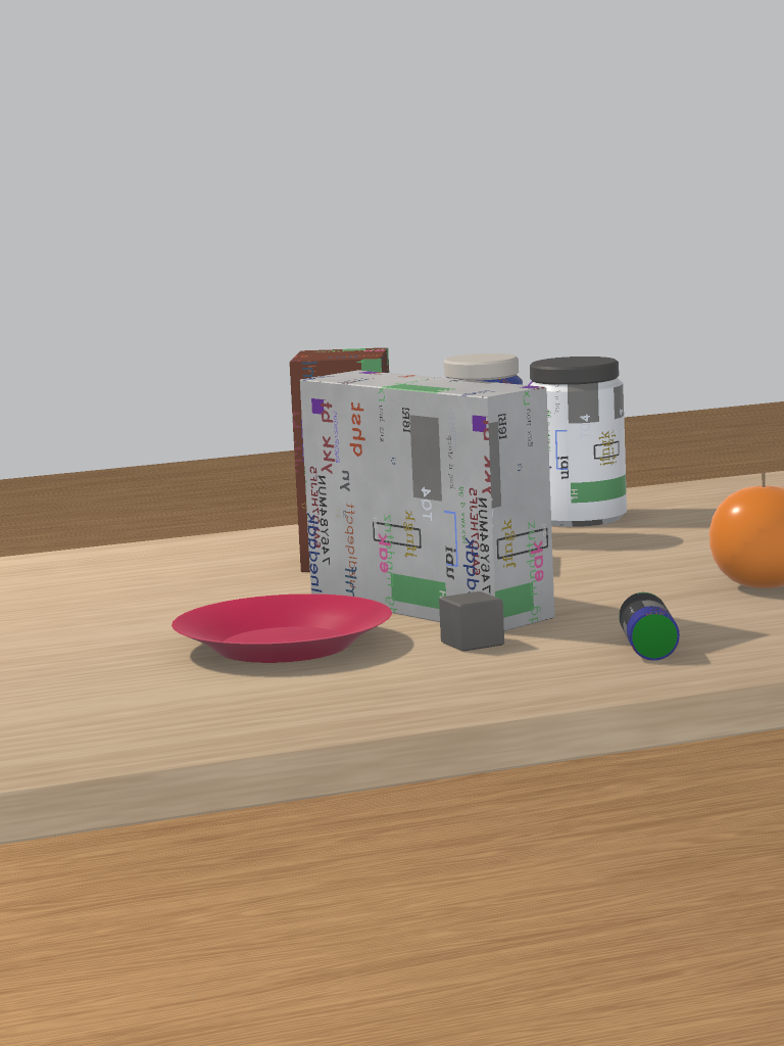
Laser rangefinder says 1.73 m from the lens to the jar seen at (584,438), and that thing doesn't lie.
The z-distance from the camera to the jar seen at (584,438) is 1.73 m.
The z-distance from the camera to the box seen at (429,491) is 1.46 m.
